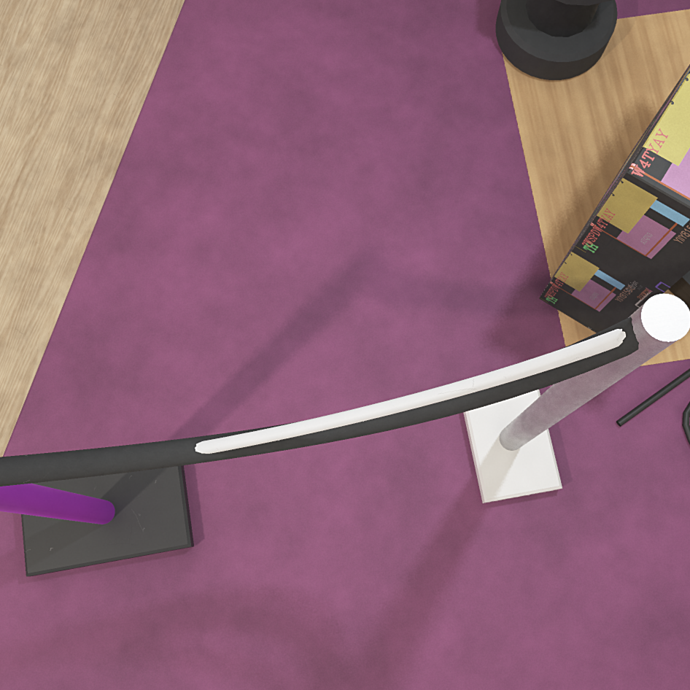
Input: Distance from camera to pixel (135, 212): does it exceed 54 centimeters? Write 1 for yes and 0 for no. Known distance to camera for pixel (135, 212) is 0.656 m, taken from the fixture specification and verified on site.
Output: 1
